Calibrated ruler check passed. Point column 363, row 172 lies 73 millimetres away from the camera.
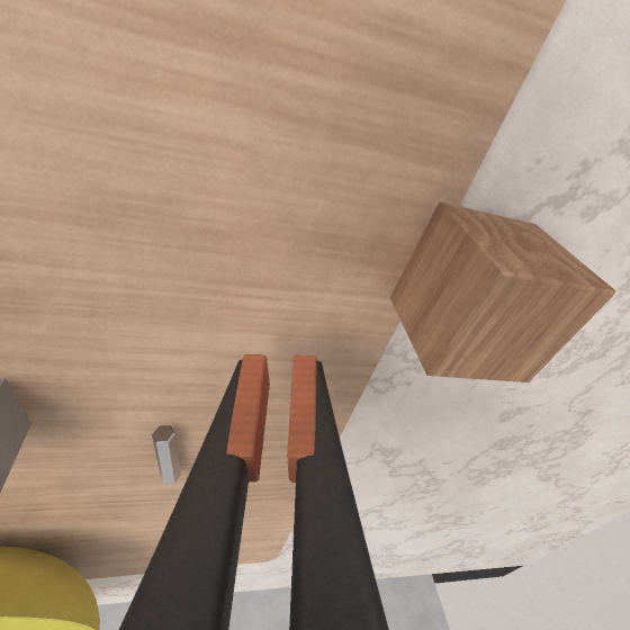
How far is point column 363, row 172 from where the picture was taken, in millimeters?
73
